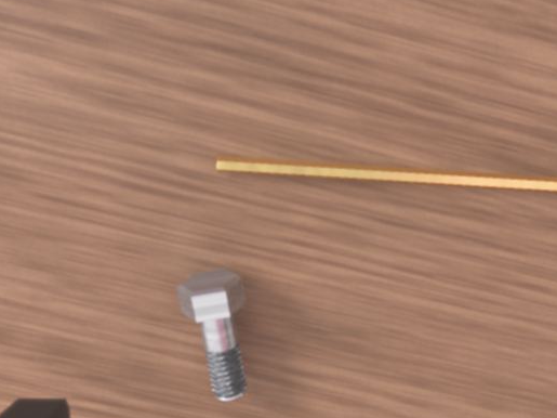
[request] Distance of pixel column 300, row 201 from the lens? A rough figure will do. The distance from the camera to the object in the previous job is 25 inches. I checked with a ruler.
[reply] 6 inches
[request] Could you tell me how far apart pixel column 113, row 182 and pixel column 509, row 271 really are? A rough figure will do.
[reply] 4 inches
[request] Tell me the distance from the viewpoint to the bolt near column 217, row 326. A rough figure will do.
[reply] 5 inches
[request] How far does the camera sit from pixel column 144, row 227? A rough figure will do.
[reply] 6 inches
